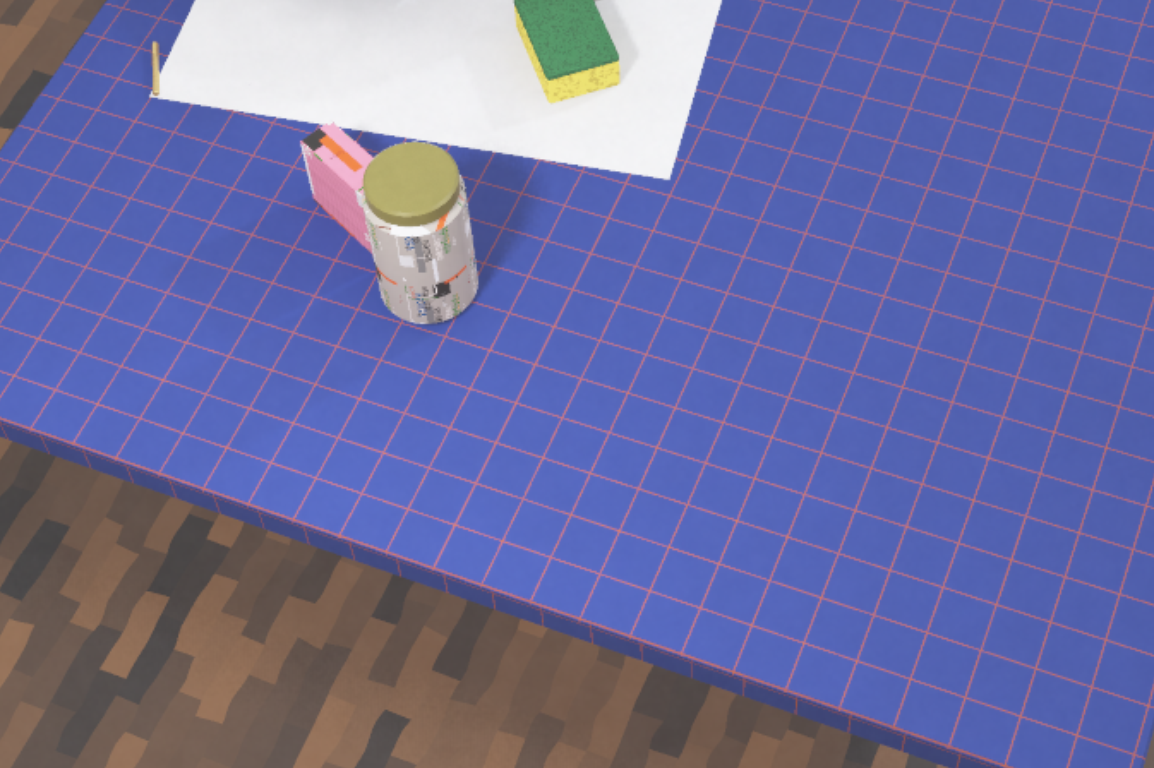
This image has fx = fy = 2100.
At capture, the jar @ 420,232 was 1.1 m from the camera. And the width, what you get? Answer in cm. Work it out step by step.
Depth ≈ 110.0 cm (given)
Opposite edges: (371, 242), (469, 223)
Apparent span = √((469 − 371)² + (242 − 223)²) = 100 px
Physical span = depth × apparent span ÷ focal length = 110.0 × 100 ÷ 2100 = 5.2 cm
